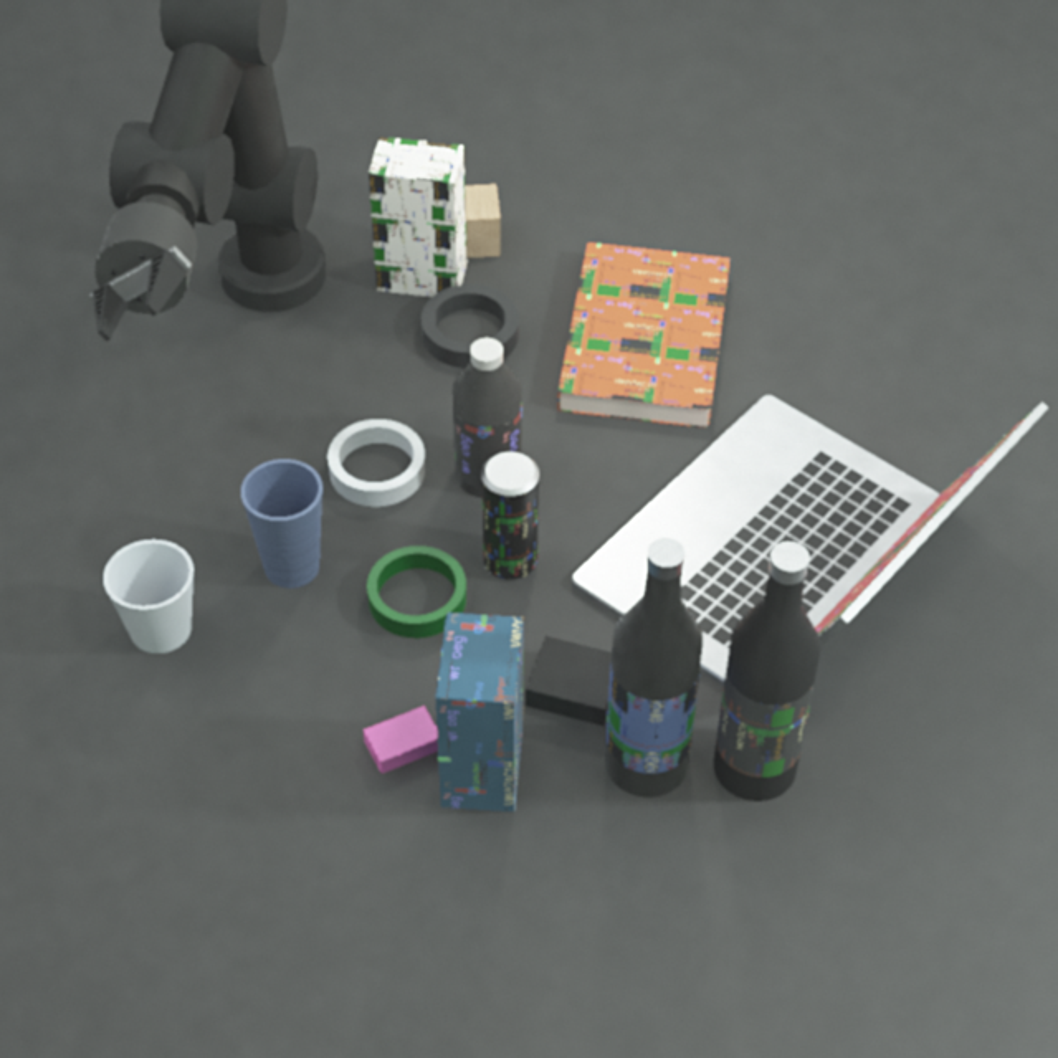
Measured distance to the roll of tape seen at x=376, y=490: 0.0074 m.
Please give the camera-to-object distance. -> I think there's been a mix-up: it looks like 1.99 m, not 0.0074 m.
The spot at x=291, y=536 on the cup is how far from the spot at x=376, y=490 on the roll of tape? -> 0.15 m
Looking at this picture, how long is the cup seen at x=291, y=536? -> 0.12 m
